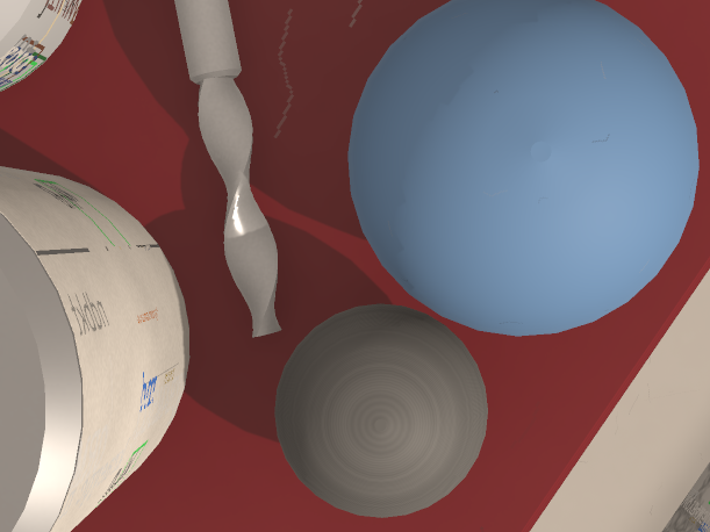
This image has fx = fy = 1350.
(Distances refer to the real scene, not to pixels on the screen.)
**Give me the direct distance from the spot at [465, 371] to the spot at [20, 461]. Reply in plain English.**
Straight line: 102 mm.

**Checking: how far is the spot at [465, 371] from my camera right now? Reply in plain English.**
I'd estimate 262 mm.

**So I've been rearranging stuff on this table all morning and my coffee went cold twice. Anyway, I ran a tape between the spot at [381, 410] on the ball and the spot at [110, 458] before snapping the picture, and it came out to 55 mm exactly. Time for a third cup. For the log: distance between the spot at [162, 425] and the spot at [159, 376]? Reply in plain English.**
I get 24 mm.

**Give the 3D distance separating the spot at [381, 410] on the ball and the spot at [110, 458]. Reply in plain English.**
From what you told me, 55 mm.

